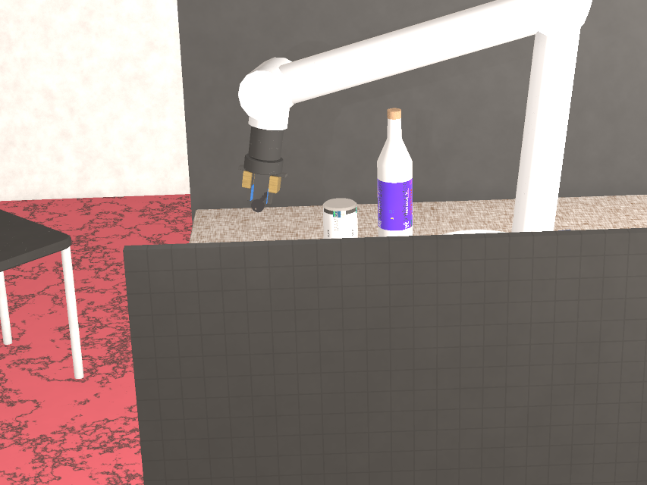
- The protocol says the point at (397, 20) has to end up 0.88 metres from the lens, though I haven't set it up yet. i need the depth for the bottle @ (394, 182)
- roughly 2.82 metres
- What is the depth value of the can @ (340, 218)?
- roughly 2.8 metres
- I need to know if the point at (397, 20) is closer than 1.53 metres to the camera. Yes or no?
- no
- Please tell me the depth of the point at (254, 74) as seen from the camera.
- roughly 2.42 metres
